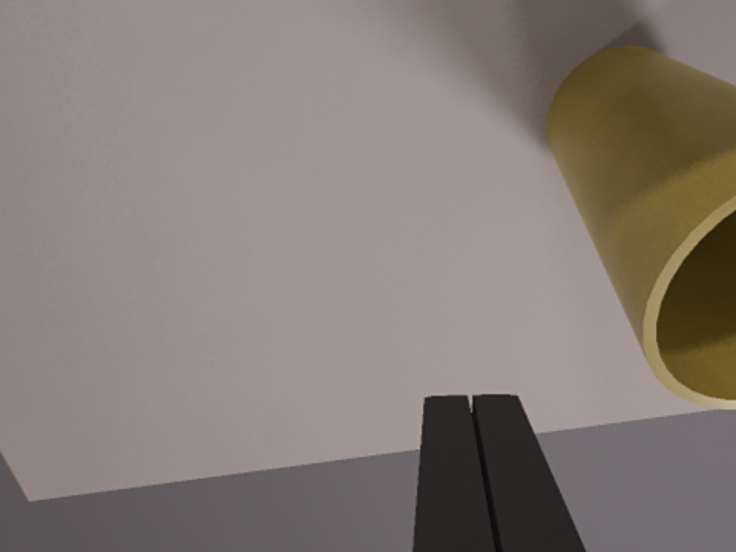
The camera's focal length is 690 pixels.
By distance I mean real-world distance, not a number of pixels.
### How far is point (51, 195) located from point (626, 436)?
1.397 m

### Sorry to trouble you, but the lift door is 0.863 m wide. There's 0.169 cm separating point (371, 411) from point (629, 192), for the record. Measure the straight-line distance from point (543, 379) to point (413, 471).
1.175 m

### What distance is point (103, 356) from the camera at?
0.266 m

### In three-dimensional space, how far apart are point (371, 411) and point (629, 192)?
About 0.169 m, going by the photo. Is 0.169 cm a typo?

